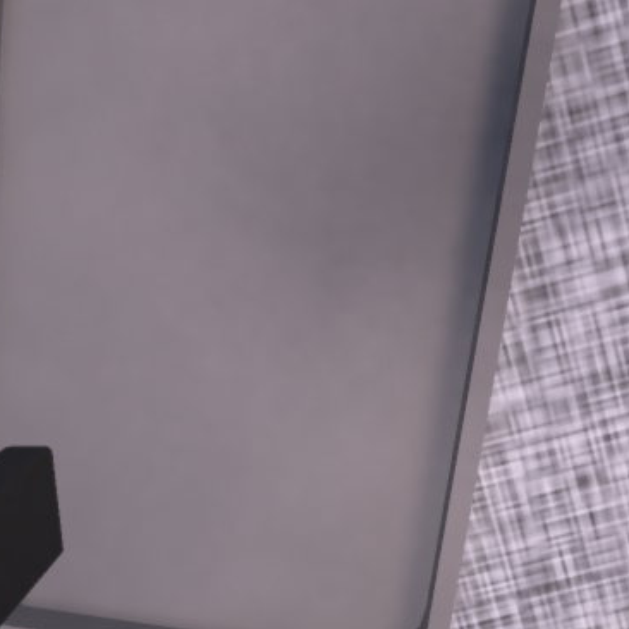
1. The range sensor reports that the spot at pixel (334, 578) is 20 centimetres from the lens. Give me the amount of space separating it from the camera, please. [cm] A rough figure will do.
It's 20 centimetres.
